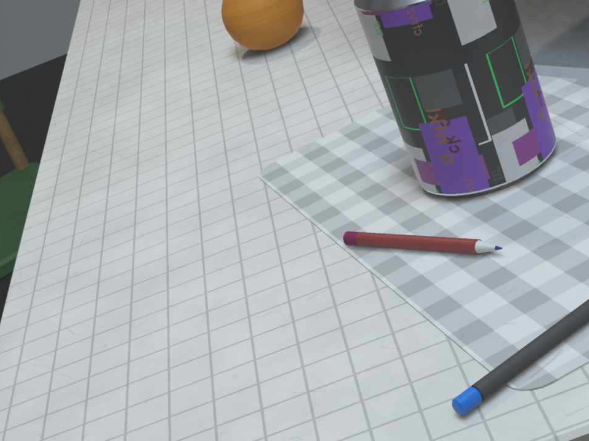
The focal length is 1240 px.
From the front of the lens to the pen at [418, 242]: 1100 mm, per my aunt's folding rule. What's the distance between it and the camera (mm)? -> 1100
